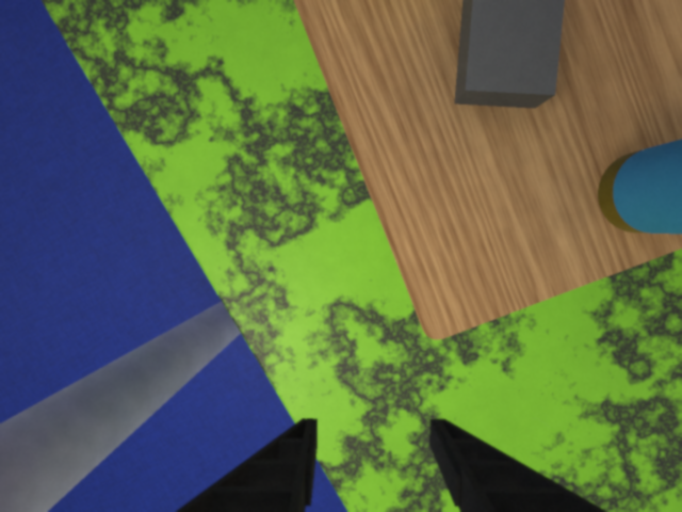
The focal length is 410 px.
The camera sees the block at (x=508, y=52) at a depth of 22.2 centimetres.
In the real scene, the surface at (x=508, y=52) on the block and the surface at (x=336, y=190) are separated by 12.1 centimetres, point to point.
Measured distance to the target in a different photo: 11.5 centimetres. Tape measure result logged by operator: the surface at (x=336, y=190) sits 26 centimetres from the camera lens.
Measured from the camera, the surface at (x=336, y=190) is 26 centimetres away.
